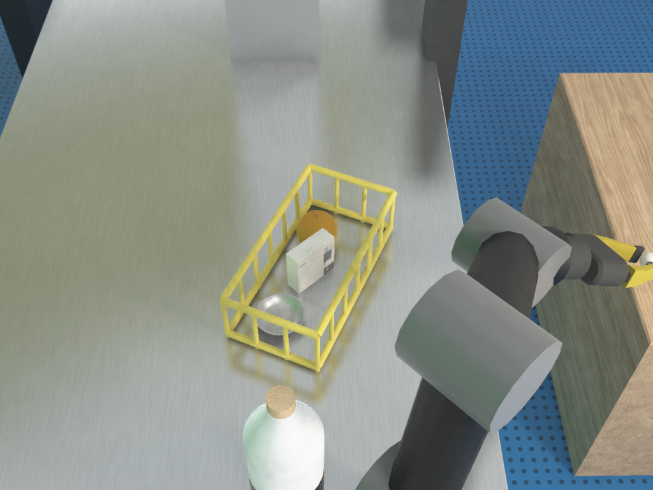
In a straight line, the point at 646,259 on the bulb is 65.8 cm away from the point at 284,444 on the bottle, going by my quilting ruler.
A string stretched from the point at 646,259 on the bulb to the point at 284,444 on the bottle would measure 65.8 cm.
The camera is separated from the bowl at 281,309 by 123.5 cm.
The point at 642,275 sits 110.2 cm from the camera.
